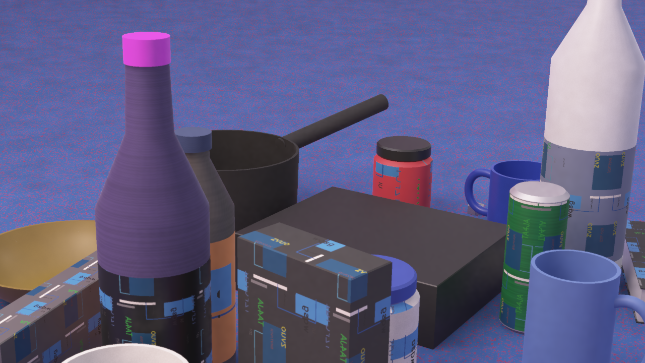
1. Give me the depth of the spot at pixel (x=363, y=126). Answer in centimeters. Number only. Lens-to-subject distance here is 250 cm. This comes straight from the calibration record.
250
